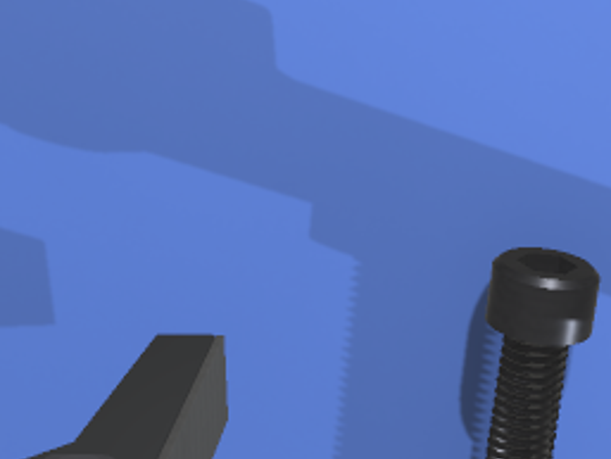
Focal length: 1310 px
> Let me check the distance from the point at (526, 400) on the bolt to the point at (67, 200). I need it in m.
0.058 metres.
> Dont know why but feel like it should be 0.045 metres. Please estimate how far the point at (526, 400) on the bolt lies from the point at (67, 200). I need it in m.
0.058 metres.
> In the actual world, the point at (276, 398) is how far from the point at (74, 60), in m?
0.047 metres.
